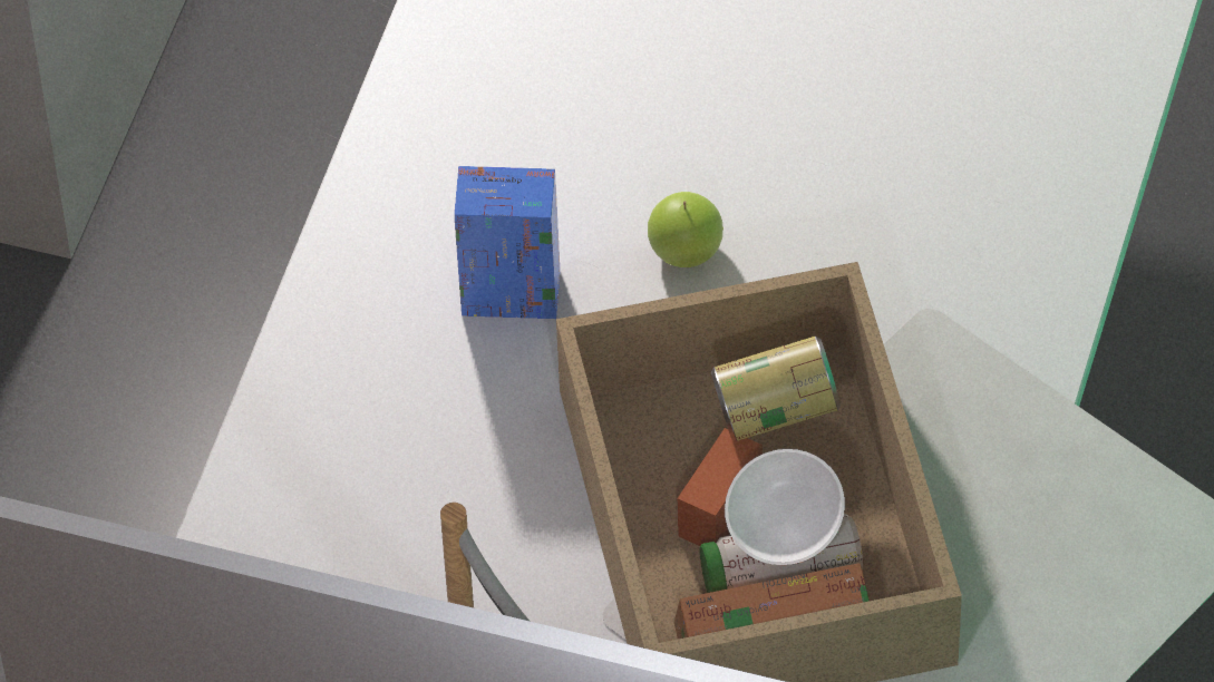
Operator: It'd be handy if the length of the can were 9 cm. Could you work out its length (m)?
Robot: About 0.11 metres.
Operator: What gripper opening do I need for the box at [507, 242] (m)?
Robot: About 0.1 metres.
